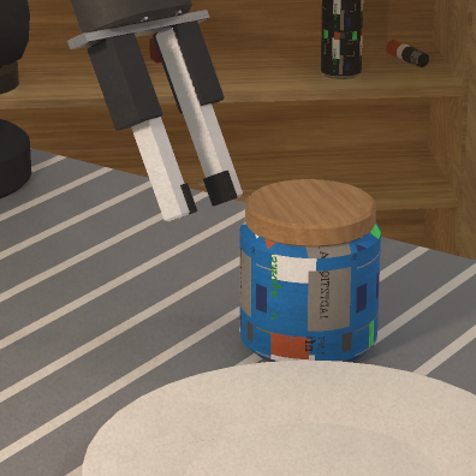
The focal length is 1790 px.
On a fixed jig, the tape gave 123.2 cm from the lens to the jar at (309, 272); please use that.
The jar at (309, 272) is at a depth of 123.2 cm.
